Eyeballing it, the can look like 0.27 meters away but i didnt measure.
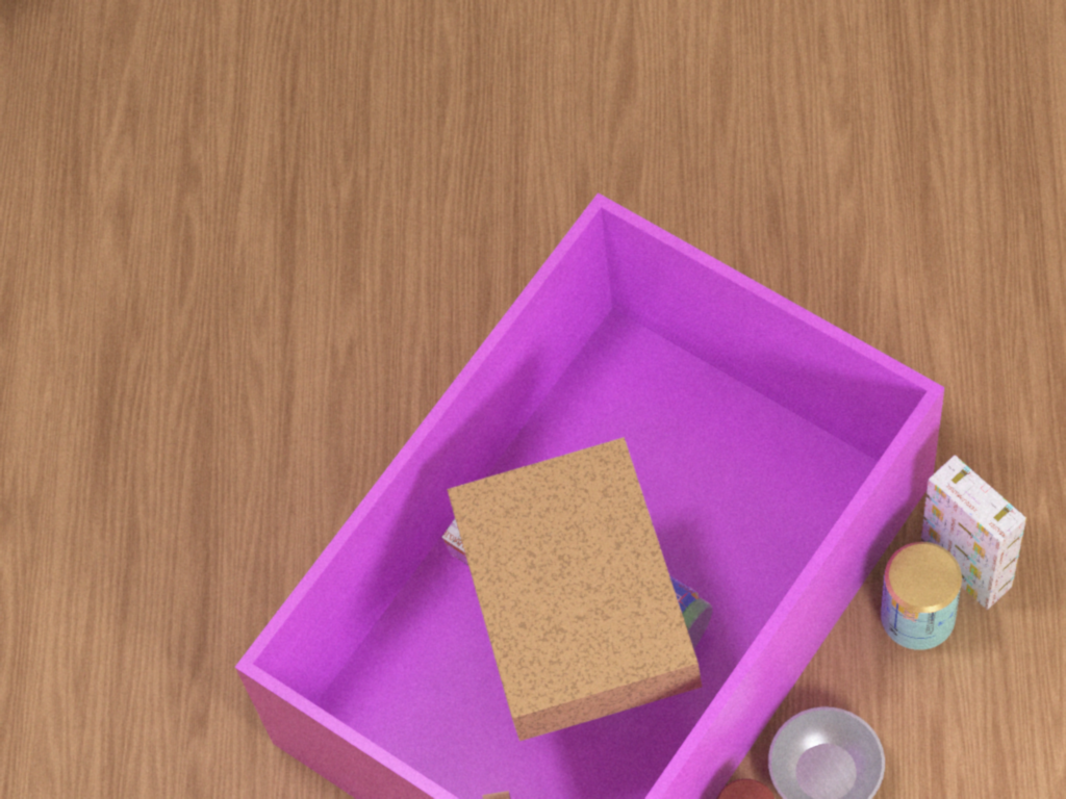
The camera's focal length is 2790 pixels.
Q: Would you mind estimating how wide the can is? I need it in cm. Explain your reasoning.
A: Depth ≈ 269.1 cm
Endpoints: (883, 589), (958, 601)
Span in pixels = √((958 − 883)² + (601 − 589)²) = 76 px
Physical span = depth × span in pixels / focal length = 269.1 × 76 / 2790 = 7.3 cm
